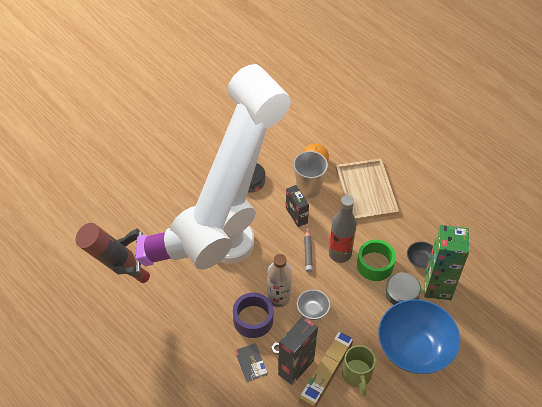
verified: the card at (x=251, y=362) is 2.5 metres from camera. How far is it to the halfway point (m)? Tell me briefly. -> That comes to 1.25 metres.
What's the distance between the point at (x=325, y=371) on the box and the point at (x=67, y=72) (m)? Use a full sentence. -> A straight line from the point at (x=325, y=371) on the box to the point at (x=67, y=72) would be 1.53 metres long.
